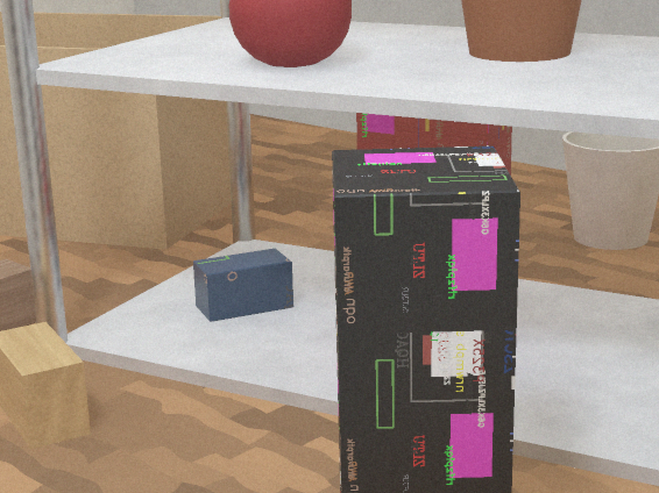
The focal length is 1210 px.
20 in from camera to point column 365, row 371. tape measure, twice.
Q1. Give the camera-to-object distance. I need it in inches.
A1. 20

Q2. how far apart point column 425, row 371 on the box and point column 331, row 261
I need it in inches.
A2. 18.1

